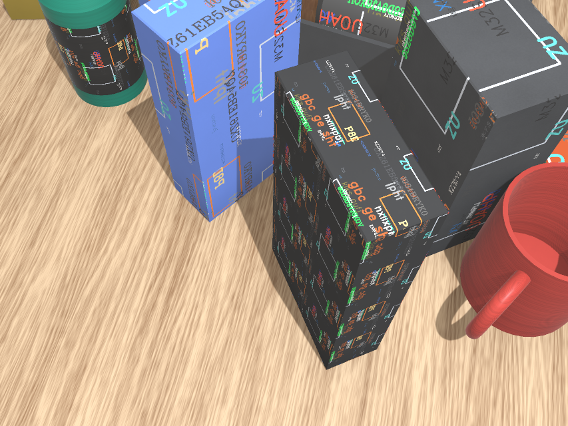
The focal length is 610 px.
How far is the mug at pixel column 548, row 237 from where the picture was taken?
Roughly 43.9 centimetres.
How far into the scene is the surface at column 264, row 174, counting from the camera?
Estimated at 46.3 centimetres.
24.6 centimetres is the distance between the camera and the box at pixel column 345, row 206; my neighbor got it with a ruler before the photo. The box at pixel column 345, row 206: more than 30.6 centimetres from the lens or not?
Nope
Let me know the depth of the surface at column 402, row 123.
The depth is 40 centimetres.
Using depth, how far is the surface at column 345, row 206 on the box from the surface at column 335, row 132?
3.6 centimetres
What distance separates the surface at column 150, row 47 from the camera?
That's 32.4 centimetres.
